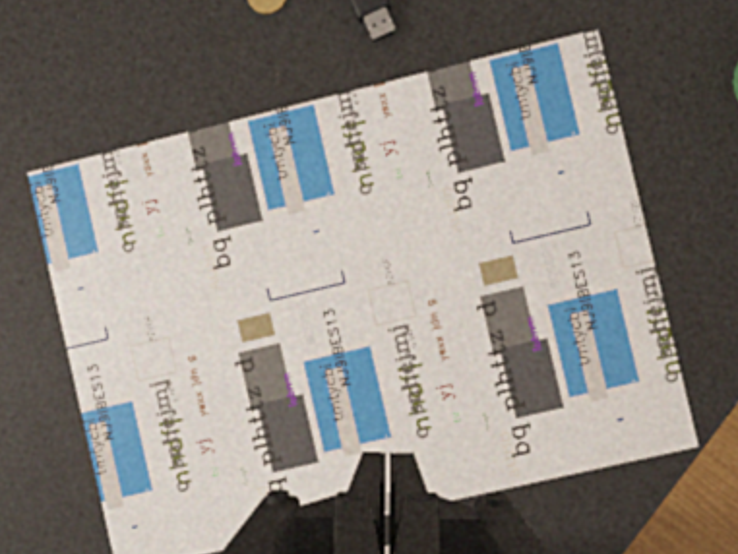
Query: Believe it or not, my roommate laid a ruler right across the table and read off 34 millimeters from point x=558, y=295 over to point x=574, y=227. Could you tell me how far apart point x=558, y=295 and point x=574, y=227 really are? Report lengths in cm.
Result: You said it's 3.4 cm.
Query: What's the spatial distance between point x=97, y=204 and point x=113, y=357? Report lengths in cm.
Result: It comes to 7.8 cm.
